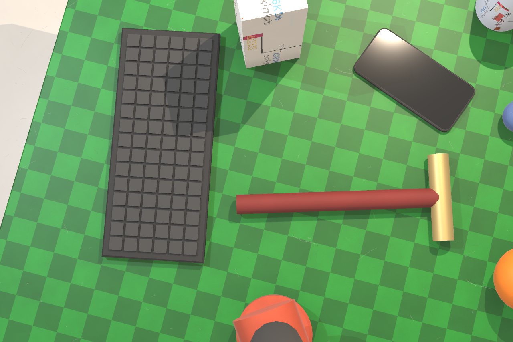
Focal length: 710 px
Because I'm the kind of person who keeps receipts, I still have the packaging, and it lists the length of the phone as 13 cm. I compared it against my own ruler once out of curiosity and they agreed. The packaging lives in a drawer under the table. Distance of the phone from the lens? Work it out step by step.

Real size = 13.0 cm (as stated)
Edges: (366, 47), (462, 112)
Size in pixels = √((462 − 366)² + (112 − 47)²) = 116 px
Distance from the camera = focal length × real size / size in pixels = 710 × 13.0 / 116 = 79.6 cm
